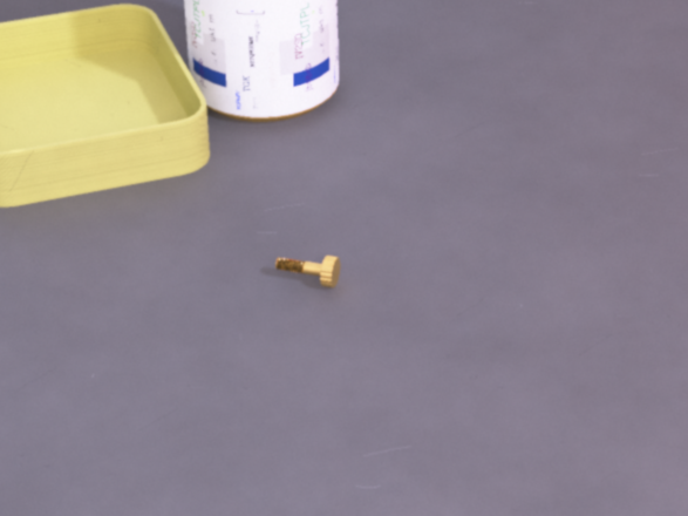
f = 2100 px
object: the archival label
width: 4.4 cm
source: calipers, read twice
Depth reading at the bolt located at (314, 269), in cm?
approximately 81.4 cm
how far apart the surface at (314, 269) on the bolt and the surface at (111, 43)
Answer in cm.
approximately 21 cm
